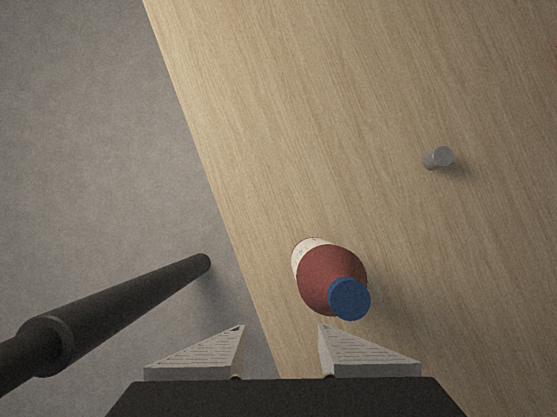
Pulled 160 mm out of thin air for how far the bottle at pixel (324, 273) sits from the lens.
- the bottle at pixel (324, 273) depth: 237 mm
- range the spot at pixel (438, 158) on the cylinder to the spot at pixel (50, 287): 1523 mm
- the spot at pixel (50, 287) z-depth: 1195 mm
